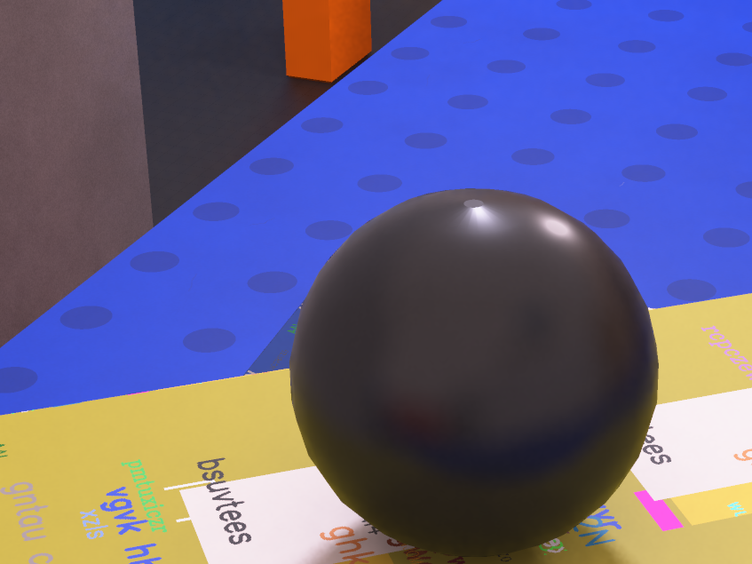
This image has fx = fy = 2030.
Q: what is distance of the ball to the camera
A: The depth is 11.2 inches.
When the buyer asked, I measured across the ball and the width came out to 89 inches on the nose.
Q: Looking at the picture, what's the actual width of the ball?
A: It looks closer to 2.2 inches, so I'd double-check that 89 inches.
